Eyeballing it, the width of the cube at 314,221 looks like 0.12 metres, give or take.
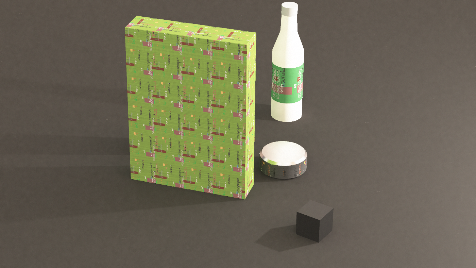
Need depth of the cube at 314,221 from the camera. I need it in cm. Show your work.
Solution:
Real size ≈ 6.7 cm
Edges: (296, 214), (332, 227)
Size in the image = √((332 − 296)² + (227 − 214)²) = 38 px
Focal length ≈ 1220 px
Depth = focal length × real size ÷ size in the image = 1220 × 6.7 ÷ 38 = 215.1 cm
